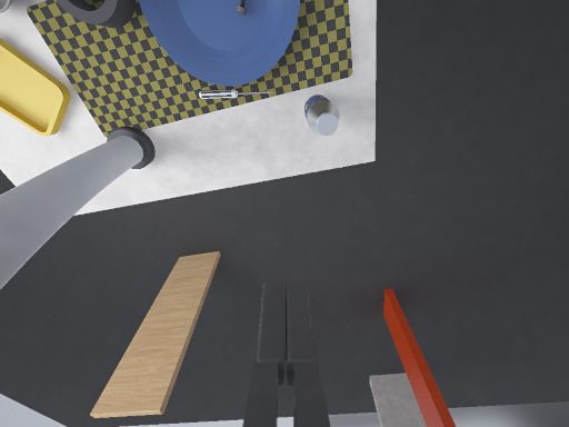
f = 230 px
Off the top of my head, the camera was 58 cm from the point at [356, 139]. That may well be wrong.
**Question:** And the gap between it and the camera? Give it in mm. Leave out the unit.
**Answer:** 500

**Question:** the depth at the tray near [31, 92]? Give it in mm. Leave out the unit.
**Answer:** 457

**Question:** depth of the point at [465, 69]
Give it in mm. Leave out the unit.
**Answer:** 1083

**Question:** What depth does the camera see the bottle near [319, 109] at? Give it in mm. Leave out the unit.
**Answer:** 351

